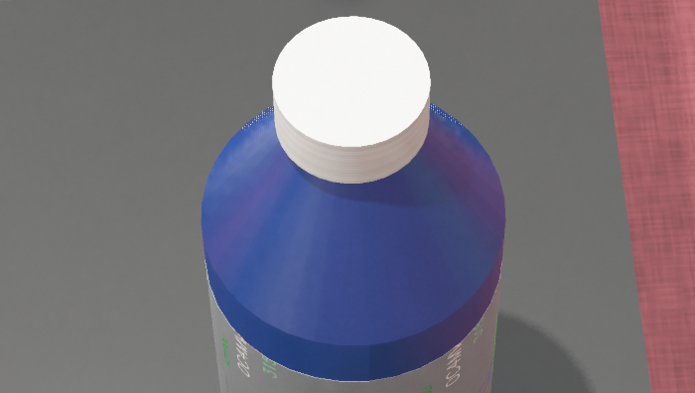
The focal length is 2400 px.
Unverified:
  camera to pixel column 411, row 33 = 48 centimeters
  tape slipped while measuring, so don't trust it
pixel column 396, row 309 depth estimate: 47.7 centimeters
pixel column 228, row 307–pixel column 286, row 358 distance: 1.6 centimeters
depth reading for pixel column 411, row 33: 65.4 centimeters
